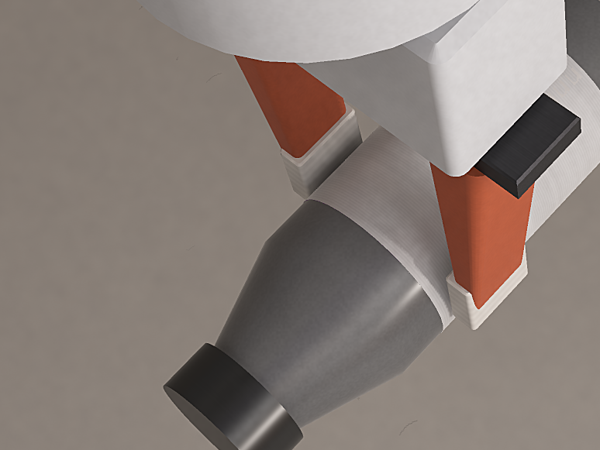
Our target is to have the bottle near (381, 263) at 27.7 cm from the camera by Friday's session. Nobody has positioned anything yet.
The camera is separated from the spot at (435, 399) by 82.5 cm.
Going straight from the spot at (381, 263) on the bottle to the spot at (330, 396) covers 3.1 cm.
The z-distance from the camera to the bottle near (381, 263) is 36.3 cm.
